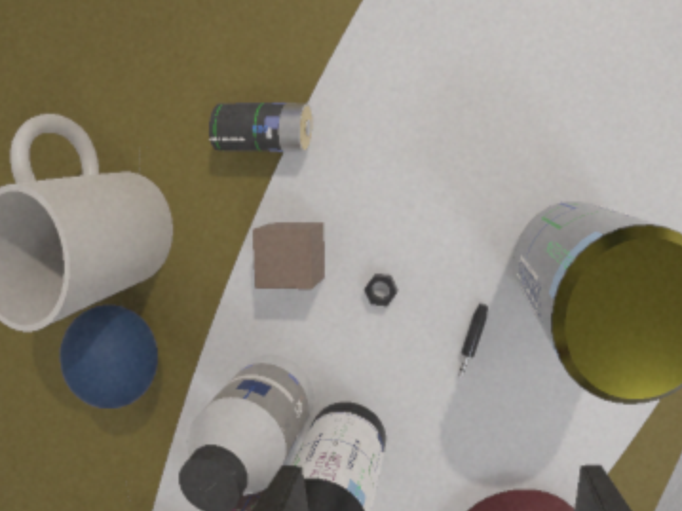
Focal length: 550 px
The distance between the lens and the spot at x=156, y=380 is 34.5 cm.
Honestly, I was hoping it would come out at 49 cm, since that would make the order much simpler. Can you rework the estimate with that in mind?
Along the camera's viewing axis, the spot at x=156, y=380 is 34.5 cm out.
